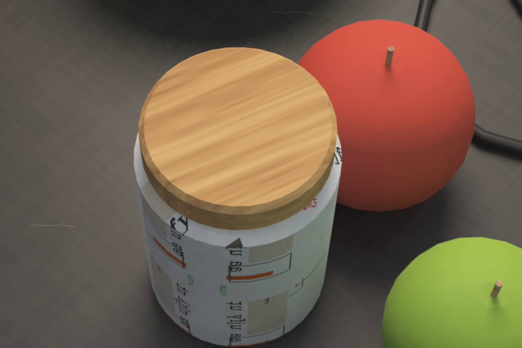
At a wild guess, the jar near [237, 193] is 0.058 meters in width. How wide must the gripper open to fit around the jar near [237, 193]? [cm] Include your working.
Depth: about 41.0 cm
Edge pixels: (141, 211), (339, 181)
Size in pixels = sqrt((339 - 141)^2 + (211 - 181)^2) = 200 px
Focal length: about 1150 px
Actual size = depth * size in pixels / focal length = 41.0 * 200 / 1150 = 7.1 cm
